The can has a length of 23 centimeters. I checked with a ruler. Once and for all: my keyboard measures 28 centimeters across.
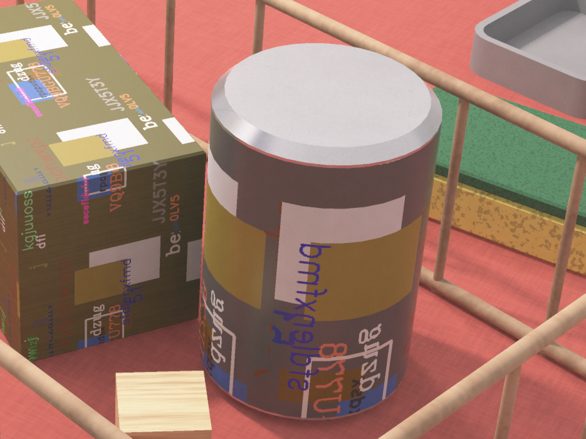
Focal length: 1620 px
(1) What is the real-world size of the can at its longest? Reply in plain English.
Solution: 23 centimeters, going by the figure you gave.
